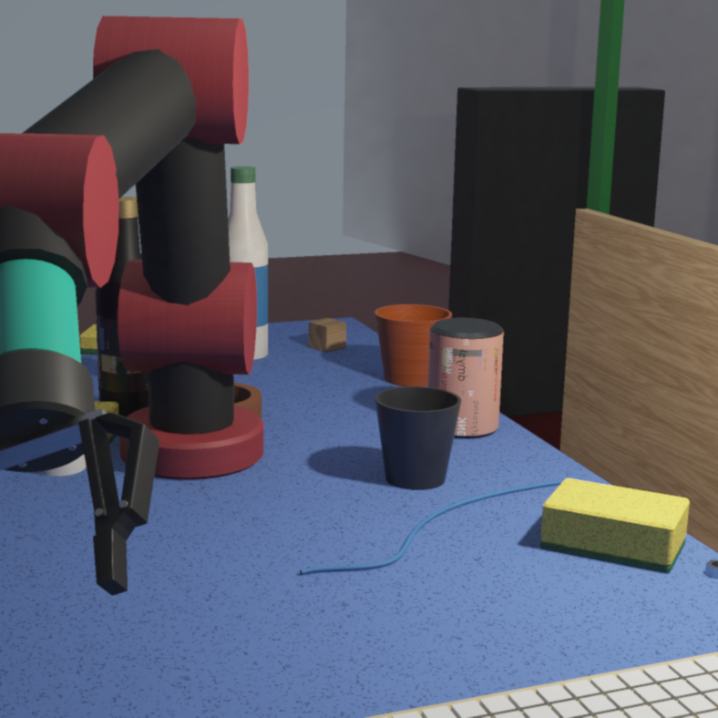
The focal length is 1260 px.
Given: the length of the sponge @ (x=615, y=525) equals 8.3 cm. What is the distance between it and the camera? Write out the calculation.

True size = 8.3 cm (as stated)
Edge pixels: (542, 513), (684, 537)
Apparent size = sqrt((684 - 542)^2 + (537 - 513)^2) = 144 px
Distance from the camera = focal length * true size / apparent size = 1260 * 8.3 / 144 = 72.6 cm
